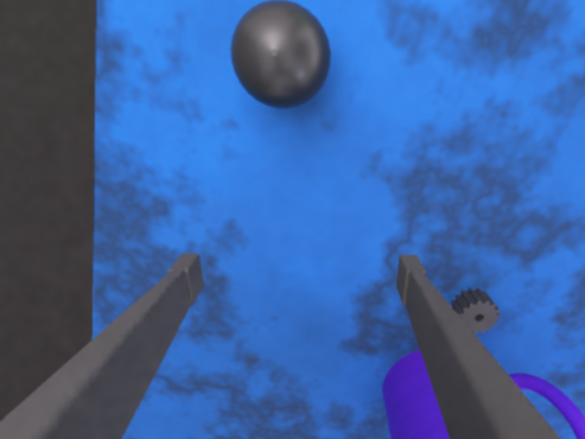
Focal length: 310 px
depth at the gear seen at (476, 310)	7.9 inches.
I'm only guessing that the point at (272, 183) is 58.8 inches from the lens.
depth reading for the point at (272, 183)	7.7 inches.
